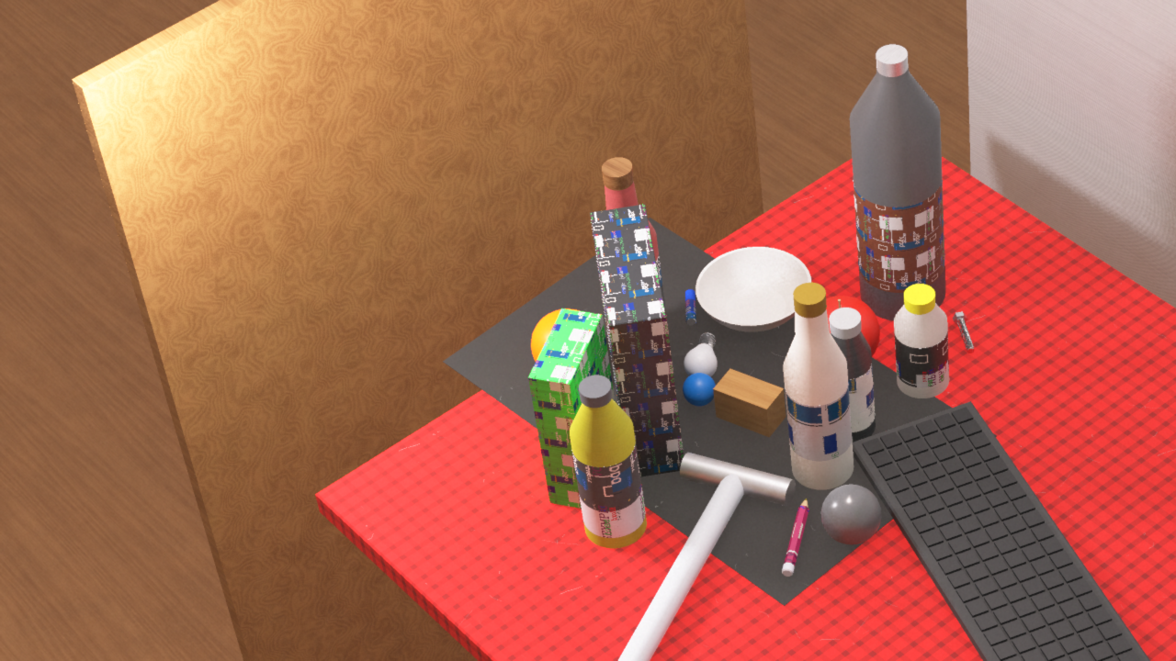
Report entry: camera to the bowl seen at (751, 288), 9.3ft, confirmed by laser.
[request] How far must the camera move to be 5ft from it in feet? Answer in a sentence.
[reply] Going by the figure you gave, it's 4.3ft.
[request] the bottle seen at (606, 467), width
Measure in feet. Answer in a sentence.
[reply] The width of the bottle seen at (606, 467) is 0.2ft.
